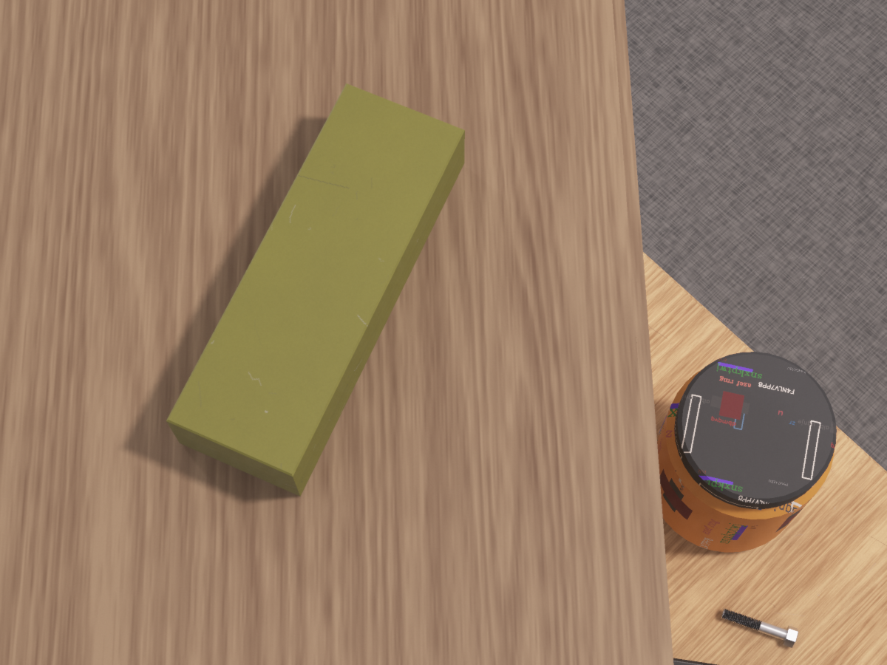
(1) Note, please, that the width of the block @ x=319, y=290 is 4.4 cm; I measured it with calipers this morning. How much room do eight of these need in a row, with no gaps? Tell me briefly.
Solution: That comes to 35.2 cm.
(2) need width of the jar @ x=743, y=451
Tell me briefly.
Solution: The jar @ x=743, y=451 measures 8.1 cm across.
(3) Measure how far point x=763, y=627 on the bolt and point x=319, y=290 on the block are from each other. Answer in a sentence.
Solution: As the crow flies, point x=763, y=627 on the bolt to point x=319, y=290 on the block is 43.6 cm.
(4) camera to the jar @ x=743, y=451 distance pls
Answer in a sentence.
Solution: Relative to the camera, the jar @ x=743, y=451 sits at a depth of 73 cm.
